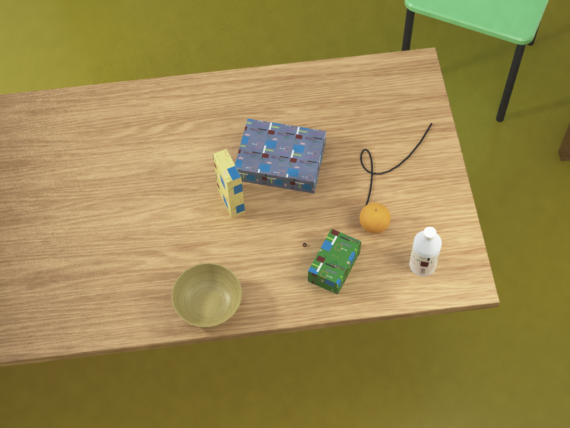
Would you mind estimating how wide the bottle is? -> 0.06 m.
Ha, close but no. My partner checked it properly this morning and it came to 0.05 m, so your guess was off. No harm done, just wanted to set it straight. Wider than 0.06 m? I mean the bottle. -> No.
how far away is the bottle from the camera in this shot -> 1.87 m.
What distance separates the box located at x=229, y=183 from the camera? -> 1.92 m.
